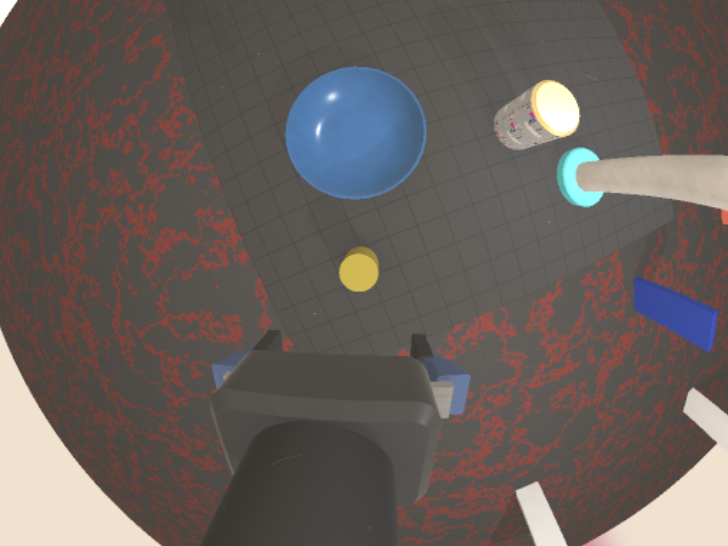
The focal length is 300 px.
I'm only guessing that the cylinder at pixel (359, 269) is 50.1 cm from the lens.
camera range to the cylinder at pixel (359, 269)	35.8 cm
